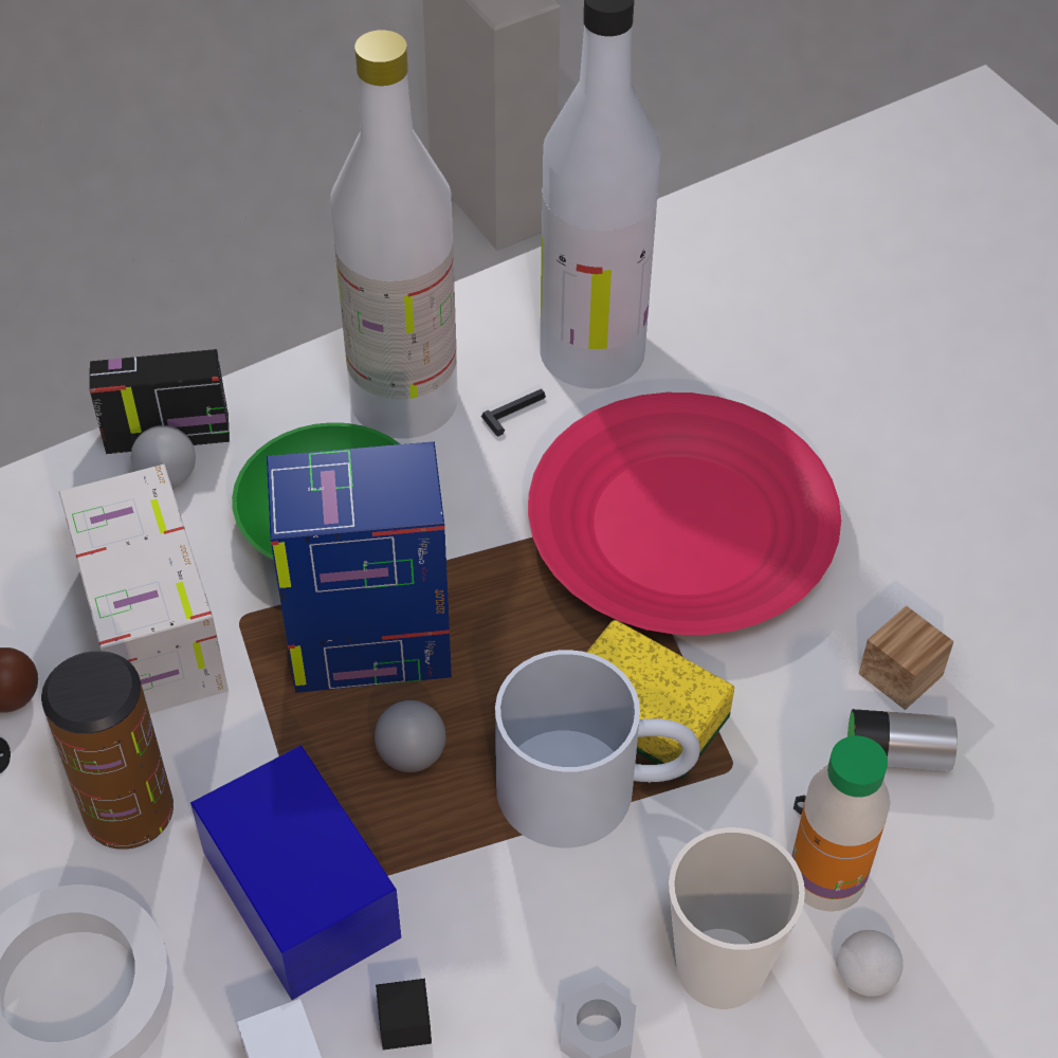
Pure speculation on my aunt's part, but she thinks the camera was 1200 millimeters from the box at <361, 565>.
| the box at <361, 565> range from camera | 1069 millimeters |
